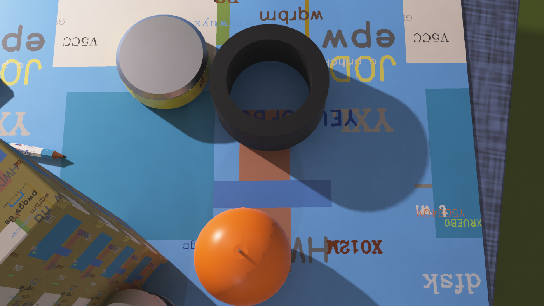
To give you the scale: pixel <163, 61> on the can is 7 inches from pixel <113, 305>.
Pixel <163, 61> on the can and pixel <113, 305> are 7 inches apart.
